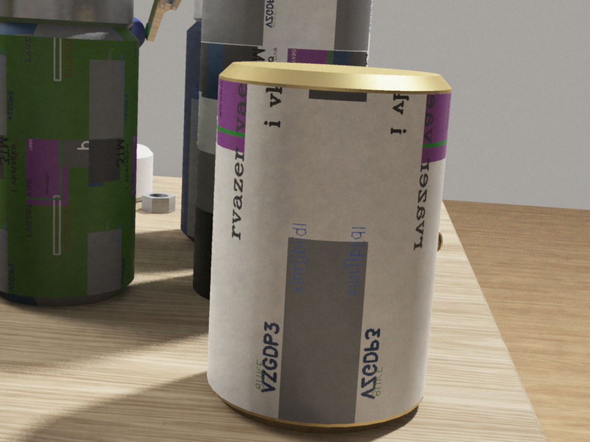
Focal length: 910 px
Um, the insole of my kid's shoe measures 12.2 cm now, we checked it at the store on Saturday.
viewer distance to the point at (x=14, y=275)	38 cm
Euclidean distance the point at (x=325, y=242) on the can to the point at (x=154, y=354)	10.7 cm
